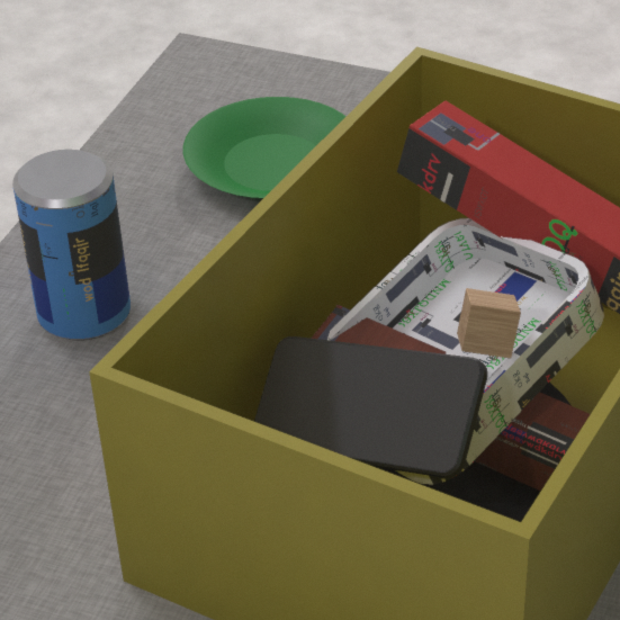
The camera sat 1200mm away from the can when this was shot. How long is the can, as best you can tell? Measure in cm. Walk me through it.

Distance from the camera ≈ 120.0 cm (your figure)
Edge pixels: (57, 150), (91, 338)
Size in the image = √((91 − 57)² + (338 − 150)²) = 191 px
Focal length ≈ 1680 px
Physical size = distance from the camera × size in the image / focal length = 120.0 × 191 / 1680 = 13.6 cm
